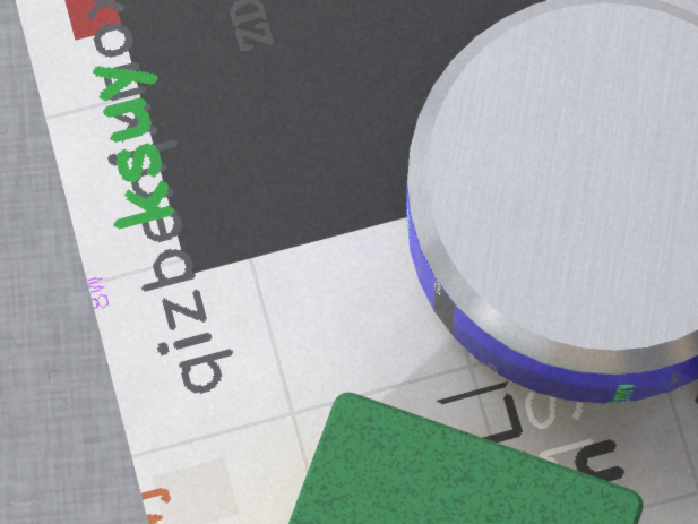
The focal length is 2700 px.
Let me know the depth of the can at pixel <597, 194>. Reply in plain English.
The z-distance from the camera to the can at pixel <597, 194> is 56.7 centimetres.
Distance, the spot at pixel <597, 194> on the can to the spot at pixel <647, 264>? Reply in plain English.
A straight line from the spot at pixel <597, 194> on the can to the spot at pixel <647, 264> would be 1.8 centimetres long.
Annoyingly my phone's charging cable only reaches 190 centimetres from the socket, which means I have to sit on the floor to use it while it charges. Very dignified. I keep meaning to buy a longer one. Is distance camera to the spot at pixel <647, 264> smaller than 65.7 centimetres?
Yes
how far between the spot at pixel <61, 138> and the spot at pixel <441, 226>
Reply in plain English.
A string stretched from the spot at pixel <61, 138> to the spot at pixel <441, 226> would measure 9.7 centimetres.
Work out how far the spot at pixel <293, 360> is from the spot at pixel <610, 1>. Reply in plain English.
Straight-line distance, the spot at pixel <293, 360> to the spot at pixel <610, 1>: 10.4 centimetres.
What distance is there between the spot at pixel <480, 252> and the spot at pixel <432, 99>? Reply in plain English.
Measured point to point, the spot at pixel <480, 252> and the spot at pixel <432, 99> are 3.6 centimetres apart.
